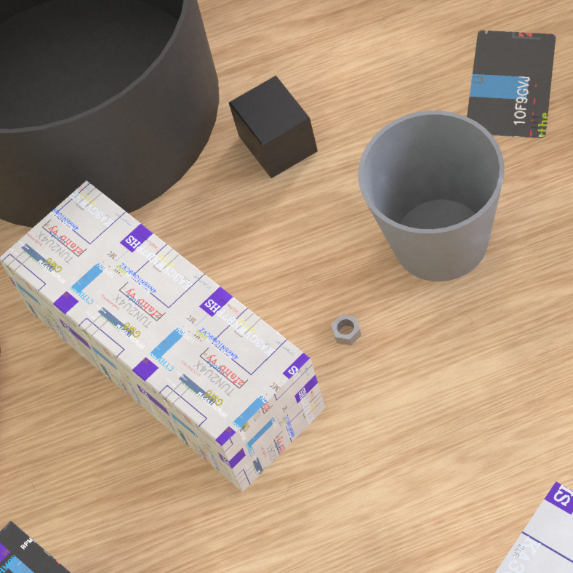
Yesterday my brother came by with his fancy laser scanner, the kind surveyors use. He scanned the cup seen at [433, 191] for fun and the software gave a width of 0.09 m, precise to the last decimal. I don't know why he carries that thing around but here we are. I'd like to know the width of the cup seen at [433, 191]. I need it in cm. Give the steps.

True span ≈ 9.0 cm (given)
Answer: 9.0 cm
